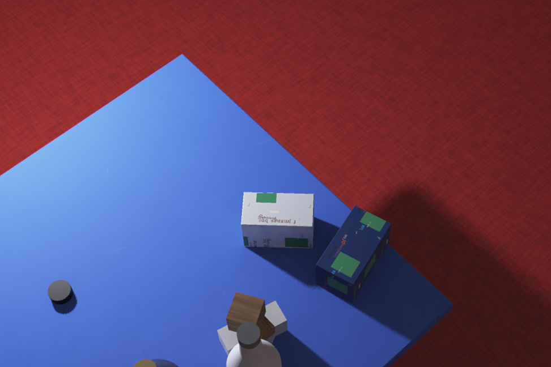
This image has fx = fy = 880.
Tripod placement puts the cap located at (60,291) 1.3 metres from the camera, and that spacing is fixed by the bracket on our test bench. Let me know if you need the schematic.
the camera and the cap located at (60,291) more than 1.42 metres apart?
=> no
